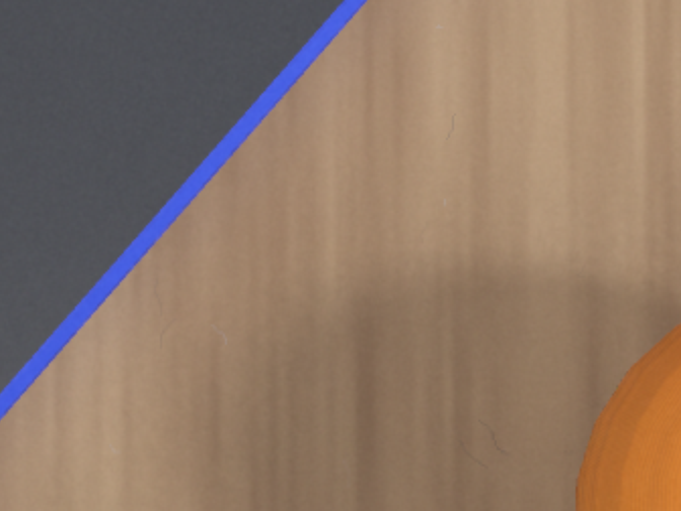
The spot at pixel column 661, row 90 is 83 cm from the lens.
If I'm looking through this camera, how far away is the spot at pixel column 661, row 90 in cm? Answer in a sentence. The depth of the spot at pixel column 661, row 90 is 83 cm.
